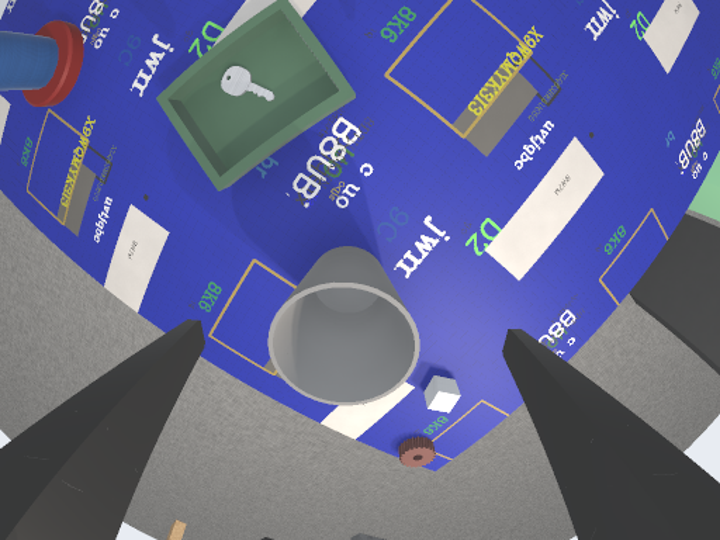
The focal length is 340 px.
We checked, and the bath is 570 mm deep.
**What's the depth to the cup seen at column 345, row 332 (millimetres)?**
276 mm

